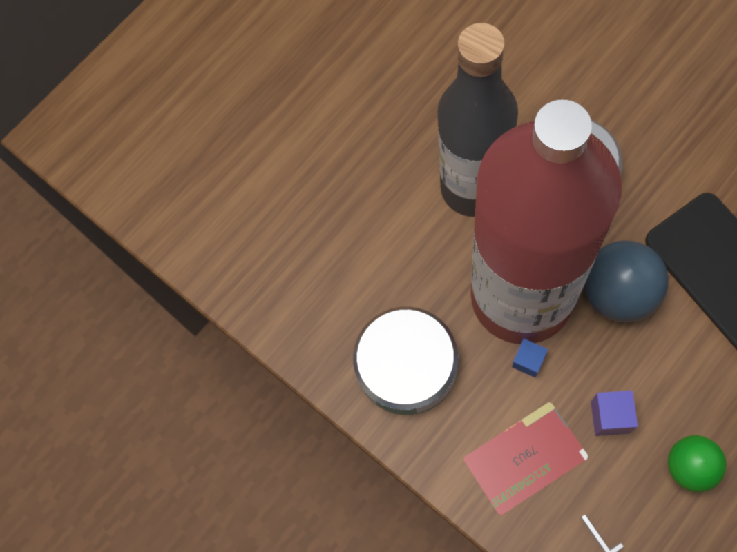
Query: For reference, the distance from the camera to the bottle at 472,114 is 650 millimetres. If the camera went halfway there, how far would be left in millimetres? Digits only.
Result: 325
